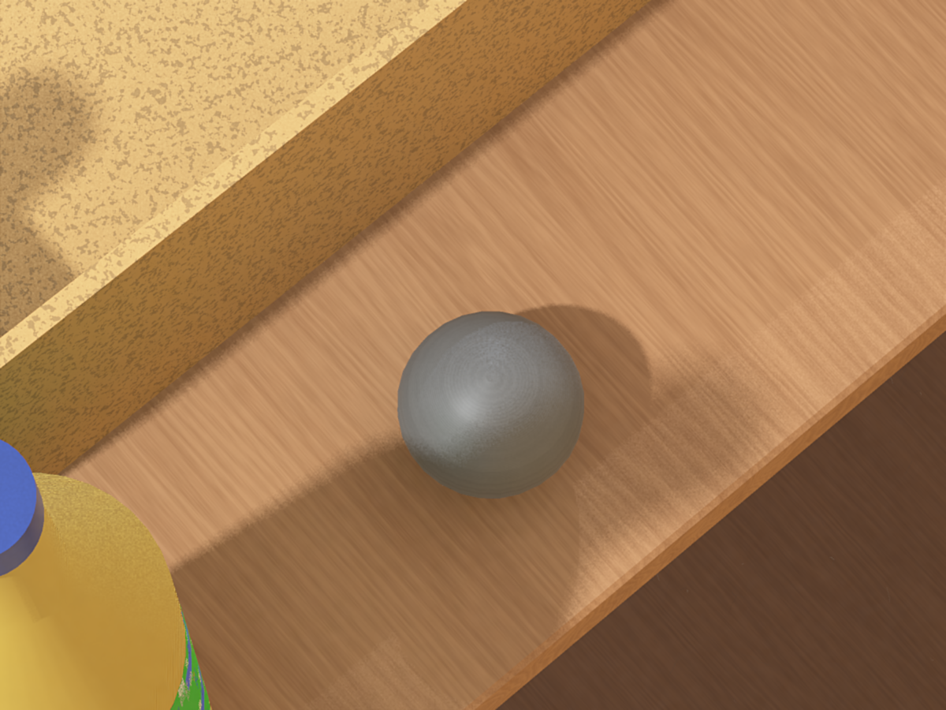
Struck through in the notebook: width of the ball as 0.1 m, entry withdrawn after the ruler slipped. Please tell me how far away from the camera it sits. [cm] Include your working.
Actual size ≈ 5.6 cm
Edges: (397, 405), (583, 405)
Apparent size = 583 − 397 = 186 px
Focal length ≈ 3750 px
Distance from the camera = focal length × actual size ÷ apparent size = 3750 × 5.6 ÷ 186 = 112.9 cm
